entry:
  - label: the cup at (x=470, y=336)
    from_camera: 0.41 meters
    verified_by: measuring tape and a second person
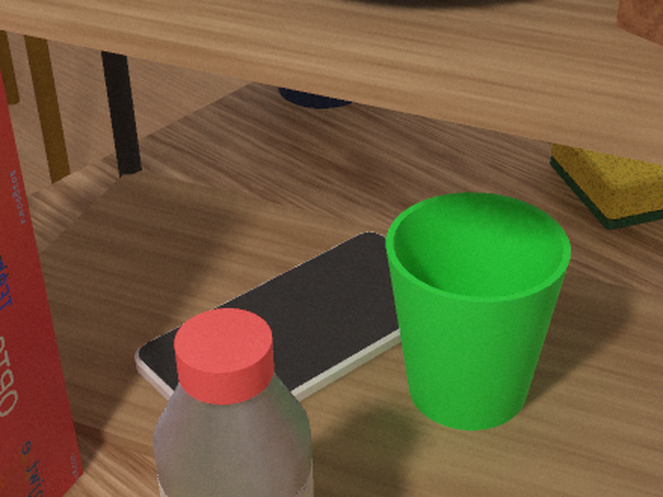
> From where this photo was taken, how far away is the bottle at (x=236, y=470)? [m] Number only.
0.325
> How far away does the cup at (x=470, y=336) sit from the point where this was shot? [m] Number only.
0.41
